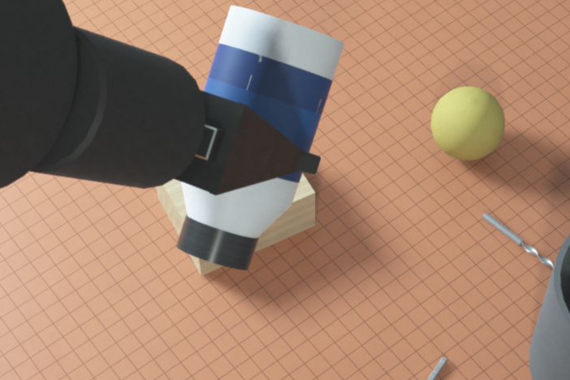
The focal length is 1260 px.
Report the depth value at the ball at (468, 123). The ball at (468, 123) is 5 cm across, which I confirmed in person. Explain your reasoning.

Real size: about 5.0 cm (given)
Opposite edges: (431, 123), (505, 123)
Apparent size = 505 - 431 = 74 px
Depth = focal length * real size / apparent size = 1260 * 5.0 / 74 = 85.1 cm
